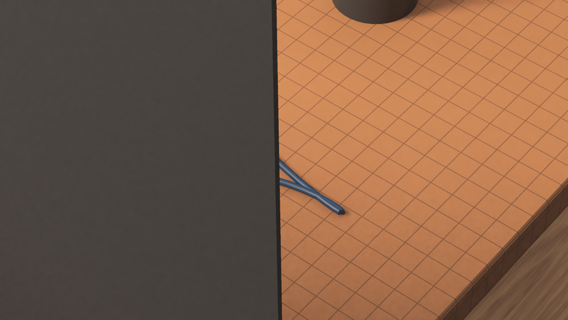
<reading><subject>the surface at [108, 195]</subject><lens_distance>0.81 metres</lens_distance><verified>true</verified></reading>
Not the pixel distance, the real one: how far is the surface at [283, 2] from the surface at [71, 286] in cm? 49.3 cm
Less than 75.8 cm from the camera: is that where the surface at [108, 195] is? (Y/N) N
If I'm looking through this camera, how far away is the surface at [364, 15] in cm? 128.4 cm
